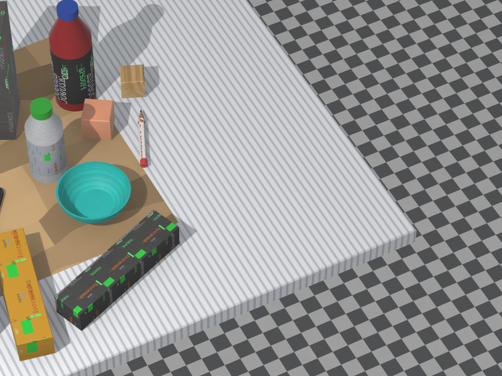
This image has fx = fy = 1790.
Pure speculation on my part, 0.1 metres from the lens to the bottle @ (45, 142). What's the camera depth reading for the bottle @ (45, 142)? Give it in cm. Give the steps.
Physical span ~ 5.2 cm
Opposite edges: (26, 142), (63, 138)
Span in pixels = sqrt((63 - 26)**2 + (142 - 138)**2) = 37 px
Depth = focal length * physical span / span in pixels = 1790 * 5.2 / 37 = 251.6 cm
